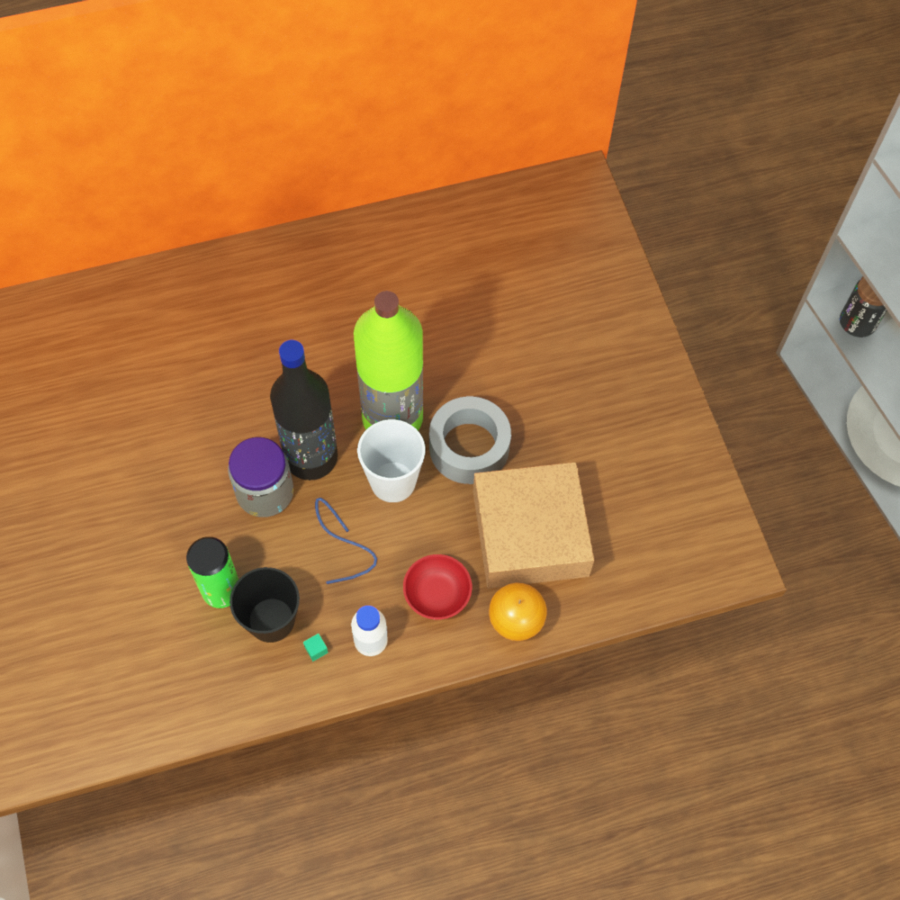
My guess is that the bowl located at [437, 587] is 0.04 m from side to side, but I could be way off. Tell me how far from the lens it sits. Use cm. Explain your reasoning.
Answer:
Real size ~ 9.1 cm
Edge pixels: (403, 586), (471, 586)
Apparent size = 471 - 403 = 68 px
Focal length ~ 1340 px
Distance from the camera = focal length * real size / apparent size = 1340 * 9.1 / 68 = 179.3 cm
